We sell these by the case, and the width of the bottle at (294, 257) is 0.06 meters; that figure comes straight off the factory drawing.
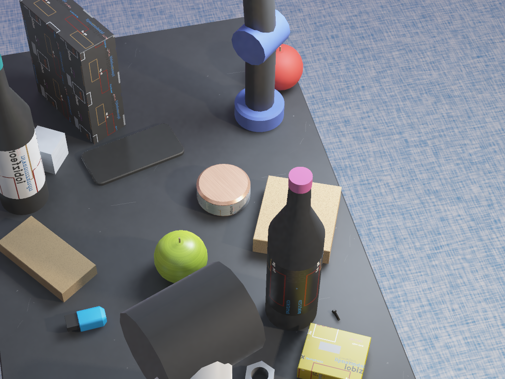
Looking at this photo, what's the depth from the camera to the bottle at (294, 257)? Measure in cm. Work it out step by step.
Physical size = 6.0 cm (as stated)
Edges: (267, 245), (323, 251)
Apparent size = √((323 - 267)² + (251 - 245)²) = 56 px
Focal length ≈ 1040 px
Depth = focal length × physical size / apparent size = 1040 × 6.0 / 56 = 111.4 cm
